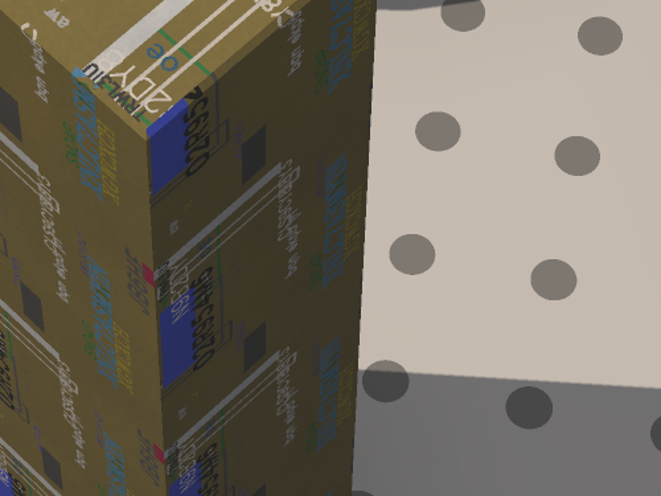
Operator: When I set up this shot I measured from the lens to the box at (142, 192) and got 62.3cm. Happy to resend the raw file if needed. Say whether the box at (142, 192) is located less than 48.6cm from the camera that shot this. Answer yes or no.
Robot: no
